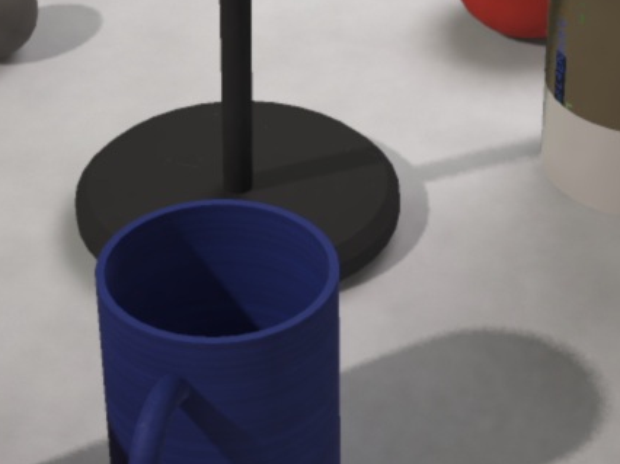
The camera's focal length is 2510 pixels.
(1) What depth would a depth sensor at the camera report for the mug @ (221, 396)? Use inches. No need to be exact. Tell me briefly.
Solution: Around 31 in.
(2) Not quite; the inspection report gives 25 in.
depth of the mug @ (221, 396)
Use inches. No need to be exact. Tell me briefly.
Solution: The depth is 25 in.
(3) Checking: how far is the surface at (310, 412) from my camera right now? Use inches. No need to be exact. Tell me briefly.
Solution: The camera is 26 in from the surface at (310, 412).
